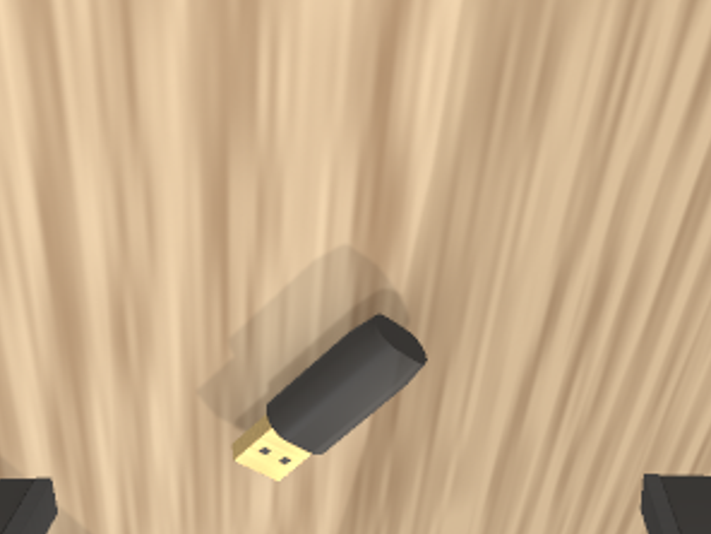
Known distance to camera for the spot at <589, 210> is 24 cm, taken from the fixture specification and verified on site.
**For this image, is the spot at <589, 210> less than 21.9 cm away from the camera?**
No

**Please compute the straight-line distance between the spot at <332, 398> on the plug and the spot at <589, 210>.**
7.3 cm

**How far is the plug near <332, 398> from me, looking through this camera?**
24.6 cm from the camera.

